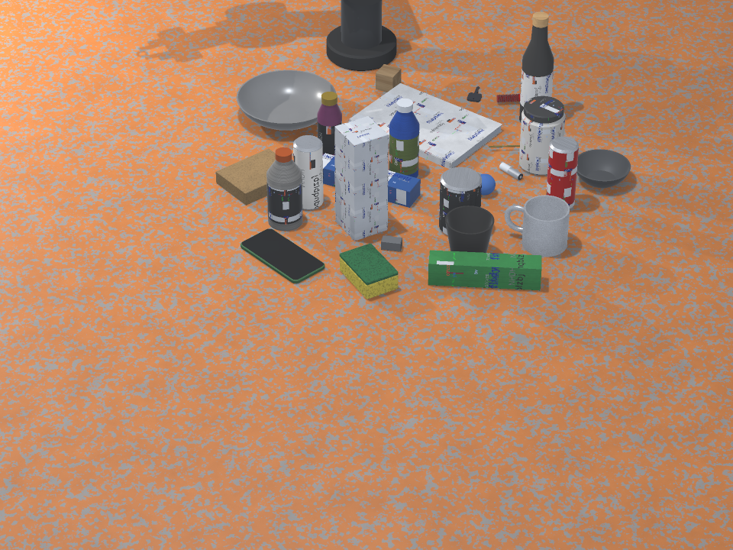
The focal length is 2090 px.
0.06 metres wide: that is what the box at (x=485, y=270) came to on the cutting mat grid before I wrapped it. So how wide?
0.06 metres
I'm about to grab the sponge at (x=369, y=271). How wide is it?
about 0.07 metres
